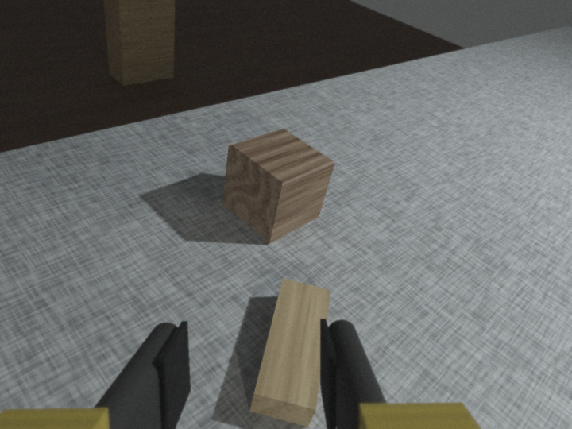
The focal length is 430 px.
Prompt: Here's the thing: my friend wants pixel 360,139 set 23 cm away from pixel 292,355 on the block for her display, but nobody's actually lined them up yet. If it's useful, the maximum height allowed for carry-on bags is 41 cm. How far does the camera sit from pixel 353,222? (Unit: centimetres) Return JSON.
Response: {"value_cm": 35.4}

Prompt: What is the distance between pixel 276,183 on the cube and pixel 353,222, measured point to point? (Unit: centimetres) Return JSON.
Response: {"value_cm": 9.7}

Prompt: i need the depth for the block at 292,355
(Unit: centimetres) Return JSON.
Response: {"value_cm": 22.7}

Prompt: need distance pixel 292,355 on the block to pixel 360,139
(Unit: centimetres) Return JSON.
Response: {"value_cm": 29.7}

